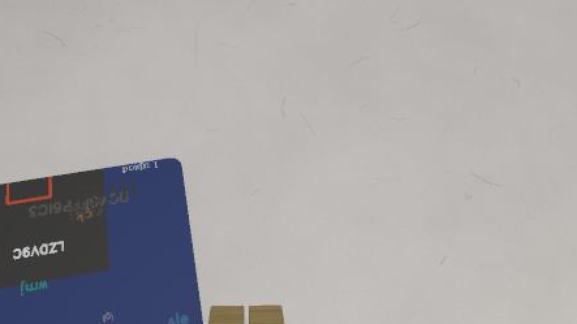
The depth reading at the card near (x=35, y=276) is 149 millimeters.
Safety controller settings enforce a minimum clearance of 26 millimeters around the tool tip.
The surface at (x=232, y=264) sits 155 millimeters from the camera.
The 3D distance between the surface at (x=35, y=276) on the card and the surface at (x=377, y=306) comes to 93 millimeters.
